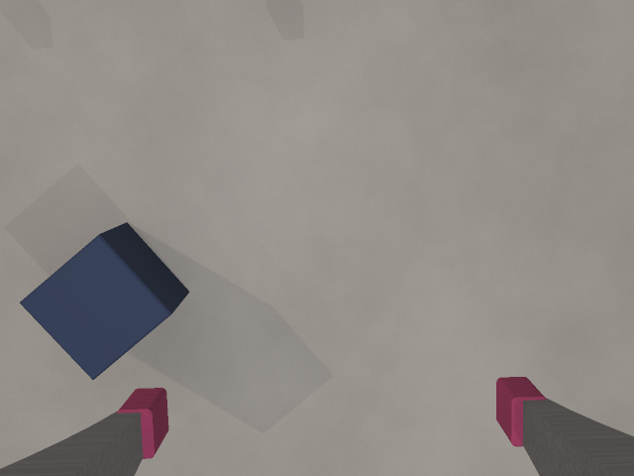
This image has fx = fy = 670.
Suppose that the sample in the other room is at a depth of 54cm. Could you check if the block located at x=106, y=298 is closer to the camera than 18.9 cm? no
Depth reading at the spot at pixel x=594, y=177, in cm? 30.7 cm
